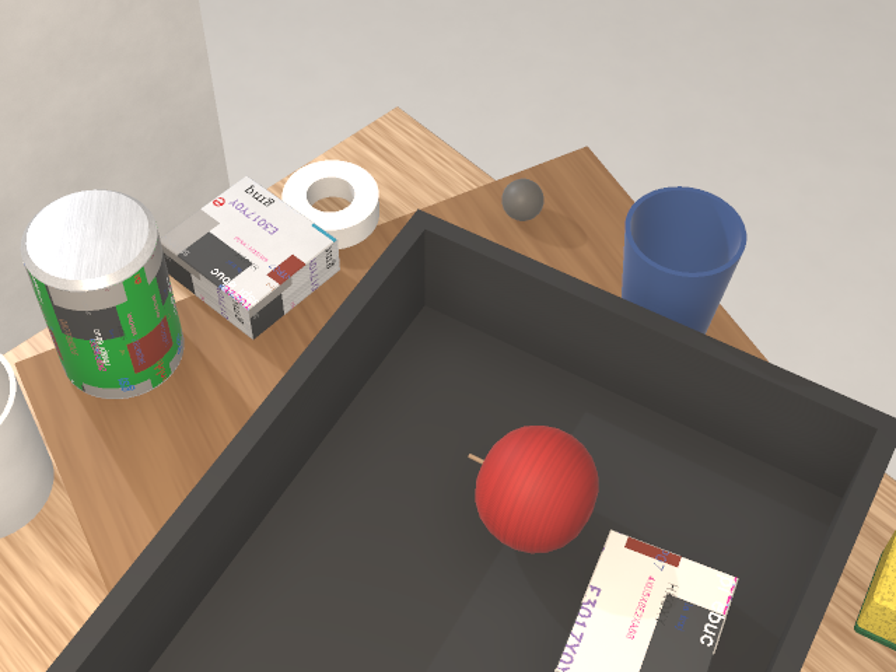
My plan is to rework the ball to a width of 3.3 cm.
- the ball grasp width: 2.8 cm
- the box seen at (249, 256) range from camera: 80 cm
